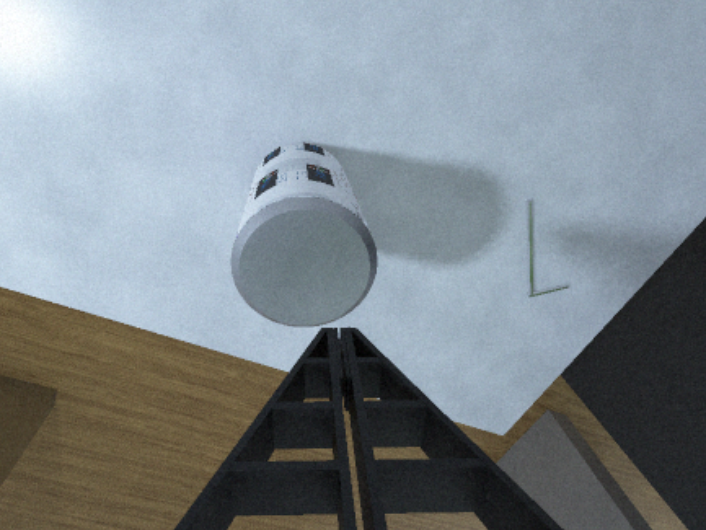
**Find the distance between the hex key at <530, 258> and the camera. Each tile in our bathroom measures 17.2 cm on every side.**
33.6 cm

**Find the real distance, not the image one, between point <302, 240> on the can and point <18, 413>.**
164.6 cm

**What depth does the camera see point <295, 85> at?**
25.7 cm

